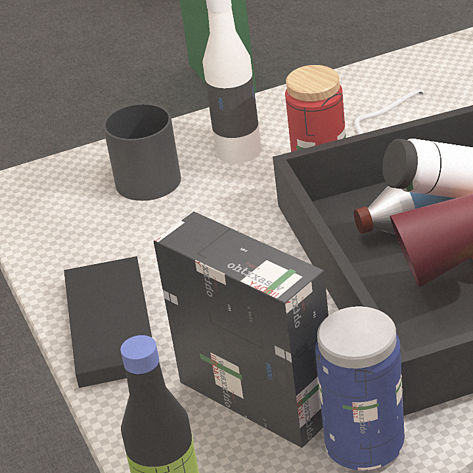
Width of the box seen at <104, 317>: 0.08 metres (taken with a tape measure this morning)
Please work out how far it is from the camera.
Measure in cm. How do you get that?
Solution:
True size ≈ 8.0 cm (given)
Edge pixels: (70, 328), (147, 314)
Apparent size = √((147 − 70)² + (328 − 314)²) = 78 px
Focal length ≈ 1350 px
Distance = focal length × true size / apparent size = 1350 × 8.0 / 78 = 138.5 cm
